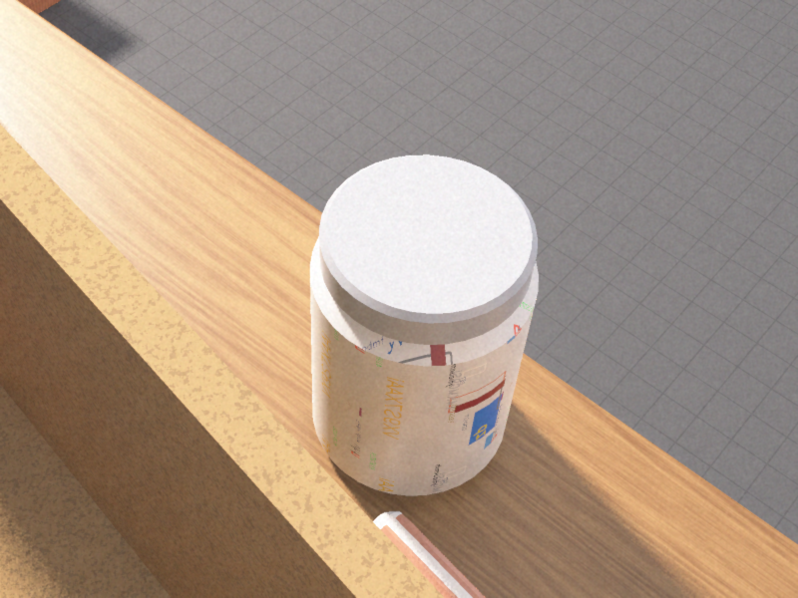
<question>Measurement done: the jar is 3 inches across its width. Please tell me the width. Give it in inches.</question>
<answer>3 inches</answer>
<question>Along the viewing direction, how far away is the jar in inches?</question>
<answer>14.6 inches</answer>
